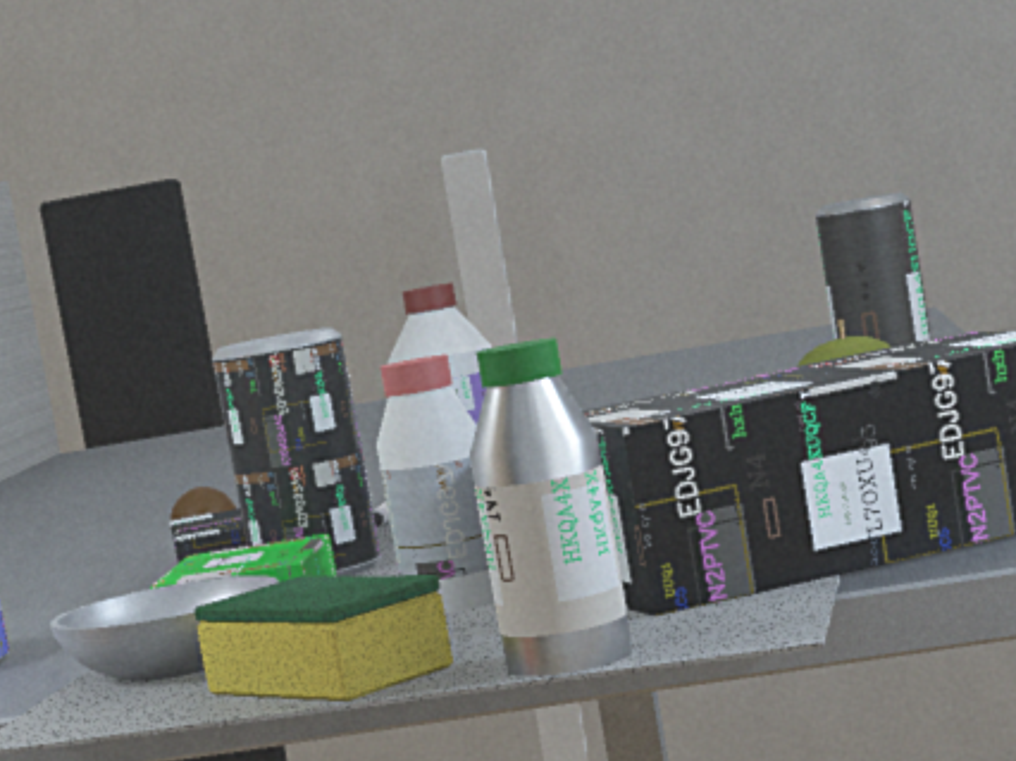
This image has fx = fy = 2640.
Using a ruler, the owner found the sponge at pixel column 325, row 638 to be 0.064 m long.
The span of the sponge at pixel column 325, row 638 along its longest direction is 0.064 m.
